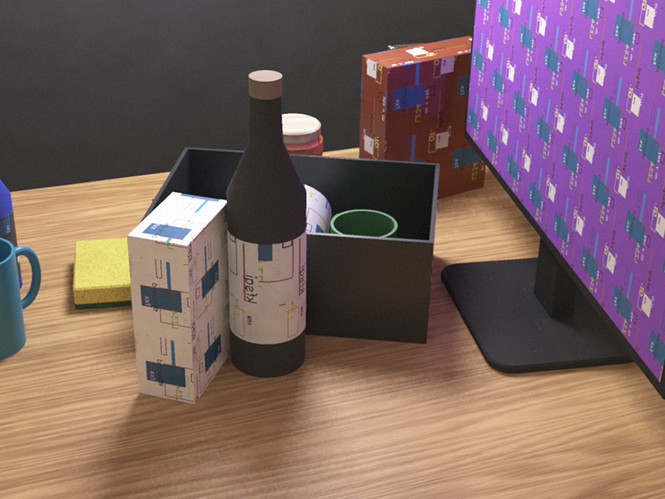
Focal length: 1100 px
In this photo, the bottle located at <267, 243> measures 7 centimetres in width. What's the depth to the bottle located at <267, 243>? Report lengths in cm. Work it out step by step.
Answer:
True size = 7.0 cm (your figure)
Edges: (227, 224), (306, 224)
Size in pixels = 306 − 227 = 79 px
Distance = focal length × true size / size in pixels = 1100 × 7.0 / 79 = 97.5 cm
